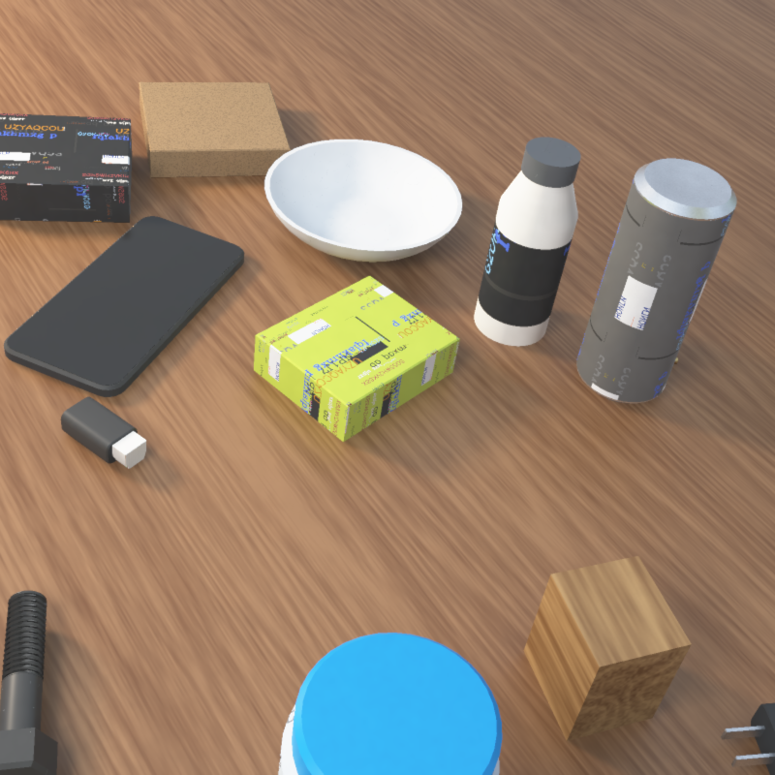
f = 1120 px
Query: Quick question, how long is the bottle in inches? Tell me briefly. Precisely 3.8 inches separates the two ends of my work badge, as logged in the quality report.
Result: Maybe 4.9 inches.
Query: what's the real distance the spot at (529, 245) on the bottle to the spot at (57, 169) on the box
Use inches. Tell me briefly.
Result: approx 11.5 inches
